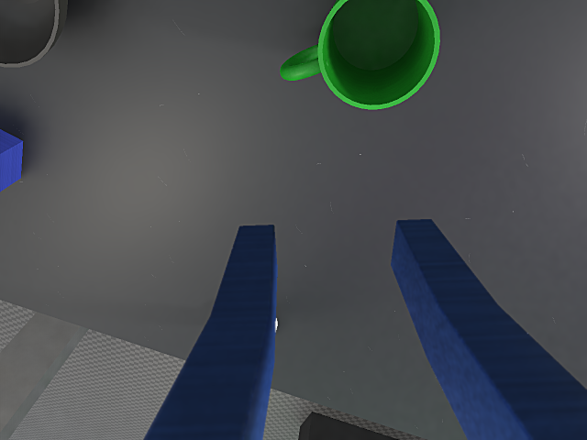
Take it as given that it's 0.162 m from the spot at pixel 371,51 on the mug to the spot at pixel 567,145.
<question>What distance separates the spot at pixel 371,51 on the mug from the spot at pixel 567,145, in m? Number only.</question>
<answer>0.162</answer>
